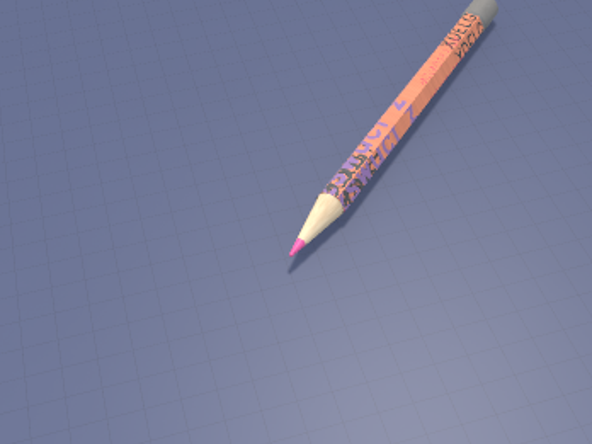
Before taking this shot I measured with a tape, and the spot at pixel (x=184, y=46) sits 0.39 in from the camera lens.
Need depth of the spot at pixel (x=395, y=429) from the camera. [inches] 8.7 in
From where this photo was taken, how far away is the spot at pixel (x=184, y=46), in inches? I think there's been a mix-up: it looks like 12.8 in, not 0.39 in.
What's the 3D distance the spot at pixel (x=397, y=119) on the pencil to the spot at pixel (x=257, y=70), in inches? 2.3 in
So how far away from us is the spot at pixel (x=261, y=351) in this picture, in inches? 9.3 in
